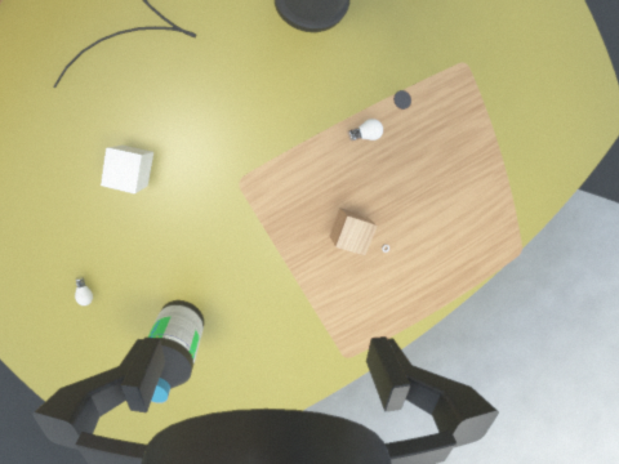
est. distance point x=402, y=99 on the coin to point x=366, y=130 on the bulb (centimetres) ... 7.2
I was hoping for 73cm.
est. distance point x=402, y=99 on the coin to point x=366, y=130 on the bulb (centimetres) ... 7.2
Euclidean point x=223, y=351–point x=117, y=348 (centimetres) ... 18
